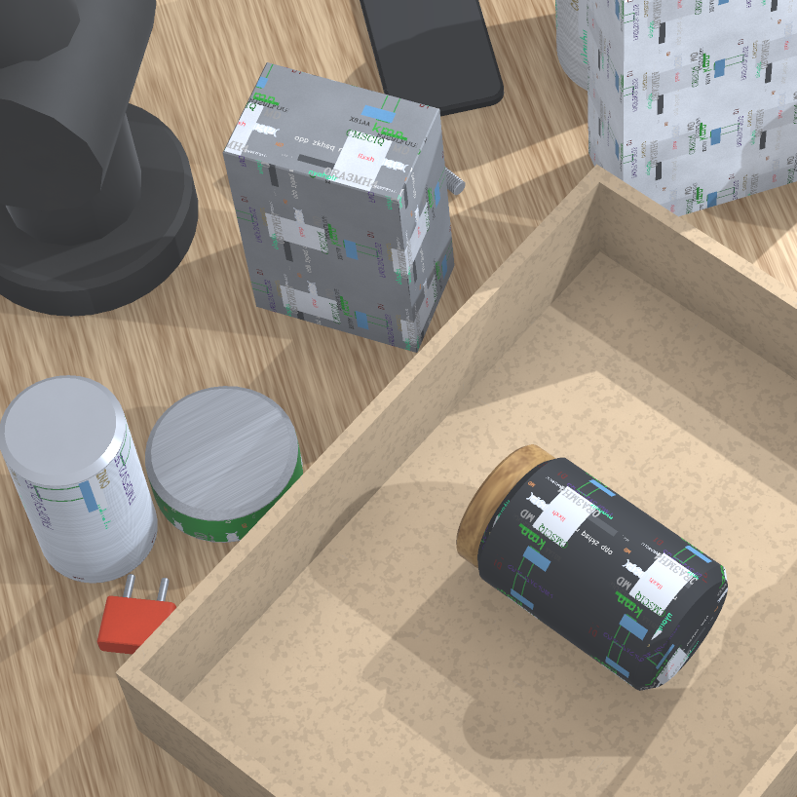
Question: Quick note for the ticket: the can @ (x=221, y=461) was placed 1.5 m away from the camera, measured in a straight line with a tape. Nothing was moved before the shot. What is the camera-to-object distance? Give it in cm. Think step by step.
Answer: Distance = 150.0 cm (your figure)
There's nothing to calculate: the depth is 150.0 cm.
